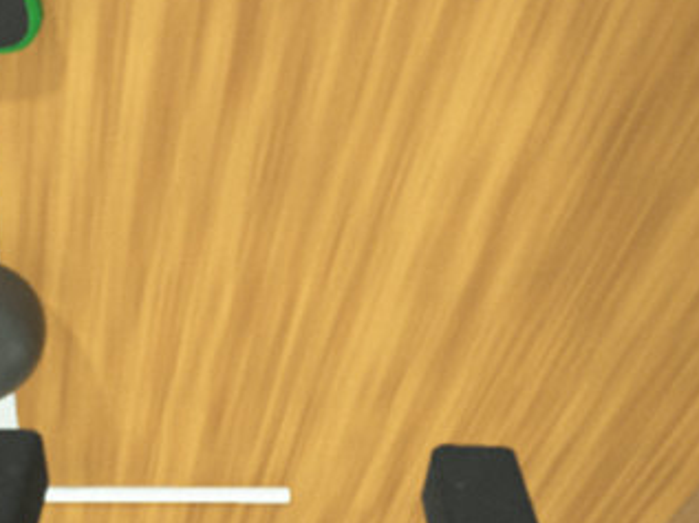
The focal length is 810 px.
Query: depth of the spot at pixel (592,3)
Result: 0.208 metres
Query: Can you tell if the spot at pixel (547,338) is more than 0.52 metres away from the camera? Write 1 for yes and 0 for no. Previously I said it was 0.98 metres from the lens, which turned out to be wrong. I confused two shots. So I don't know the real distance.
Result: 0
